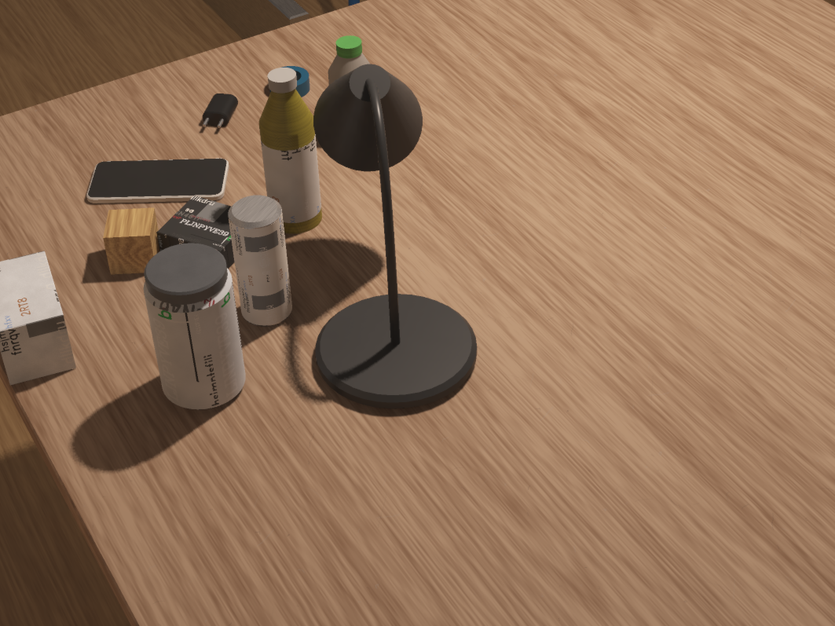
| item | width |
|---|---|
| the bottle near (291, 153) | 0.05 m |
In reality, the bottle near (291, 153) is 0.05 m wide.
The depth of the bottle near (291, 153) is 1.33 m.
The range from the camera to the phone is 1.46 m.
